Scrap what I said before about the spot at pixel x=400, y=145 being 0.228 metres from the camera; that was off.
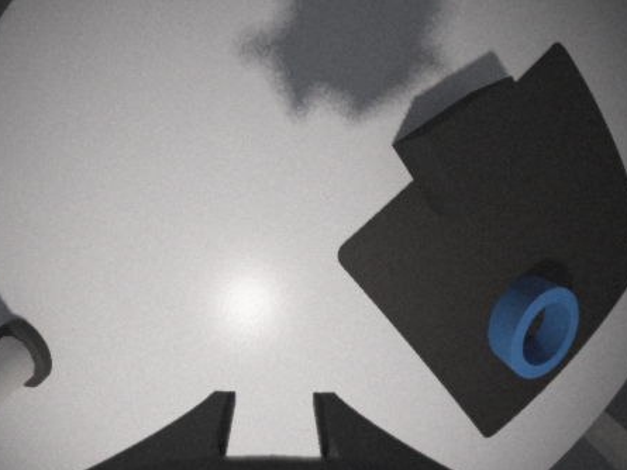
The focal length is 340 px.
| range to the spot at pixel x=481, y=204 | 0.25 metres |
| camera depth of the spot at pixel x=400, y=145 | 0.287 metres |
